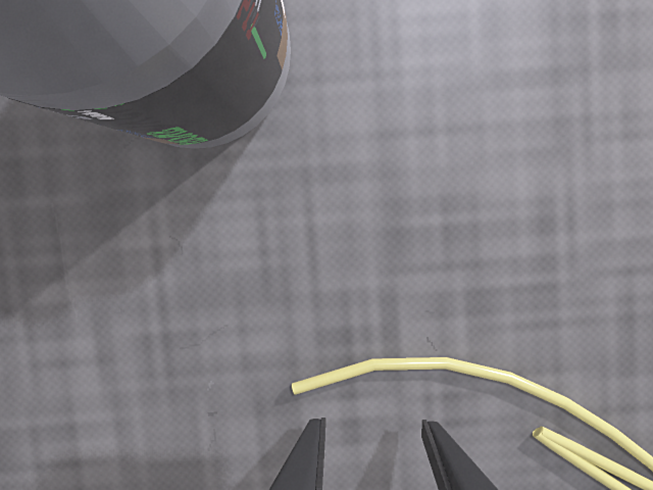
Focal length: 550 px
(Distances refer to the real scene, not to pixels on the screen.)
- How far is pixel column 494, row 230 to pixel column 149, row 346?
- 11.1 cm.
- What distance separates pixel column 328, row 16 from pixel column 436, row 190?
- 6 cm.
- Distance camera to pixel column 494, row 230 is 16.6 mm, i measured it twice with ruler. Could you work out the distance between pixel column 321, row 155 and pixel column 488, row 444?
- 10.5 cm.
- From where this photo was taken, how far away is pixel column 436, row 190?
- 16.4 cm.
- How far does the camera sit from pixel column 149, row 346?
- 16.9 cm.
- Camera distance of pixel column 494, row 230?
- That 16.6 mm doesn't fit this picture. I'd estimate 16.6 cm.
